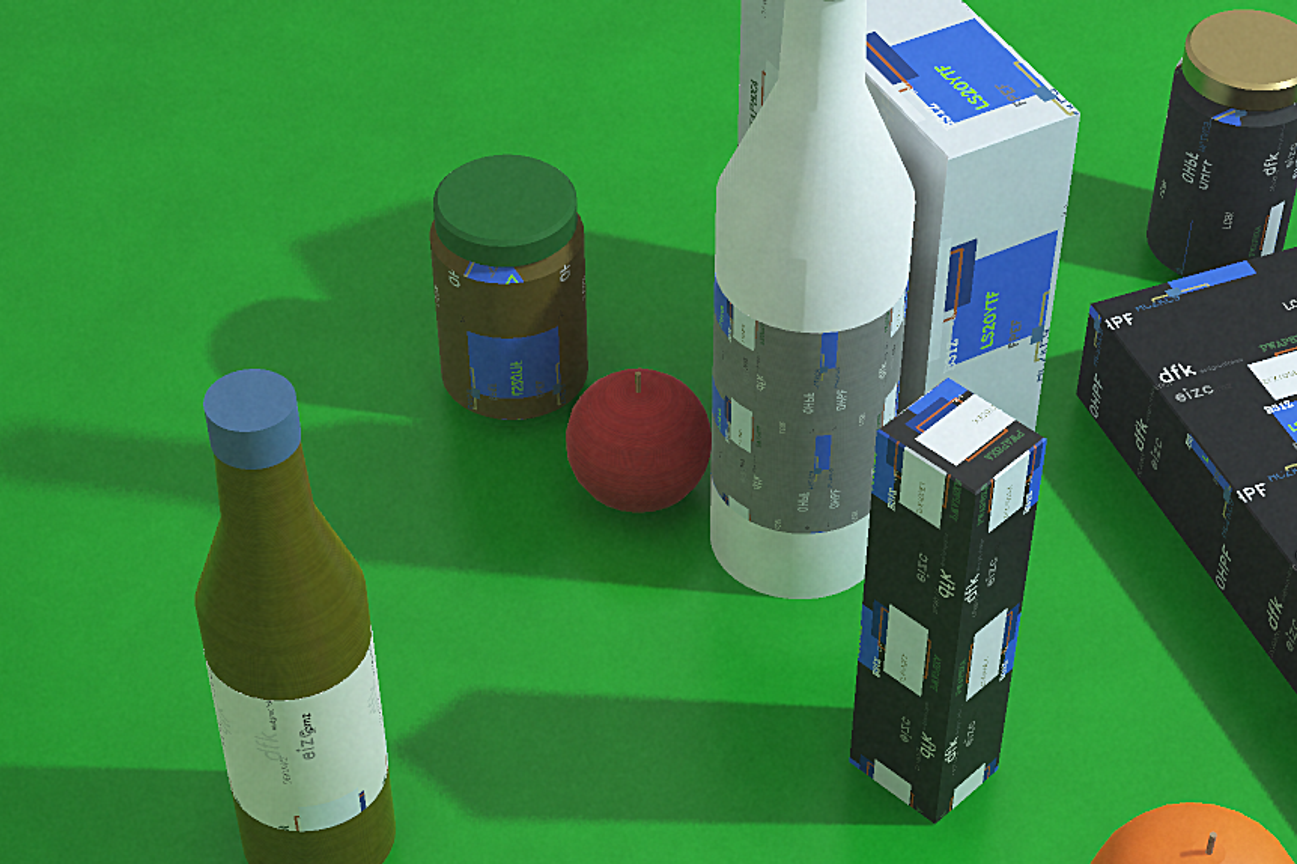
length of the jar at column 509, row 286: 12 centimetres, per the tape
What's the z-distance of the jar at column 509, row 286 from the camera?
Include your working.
Actual size ≈ 12.0 cm (given)
Opposite edges: (505, 155), (512, 418)
Size in the image = √((512 - 505)² + (418 - 155)²) = 263 px
Focal length ≈ 2650 px
Distance = focal length × actual size / size in the image = 2650 × 12.0 / 263 = 120.9 cm
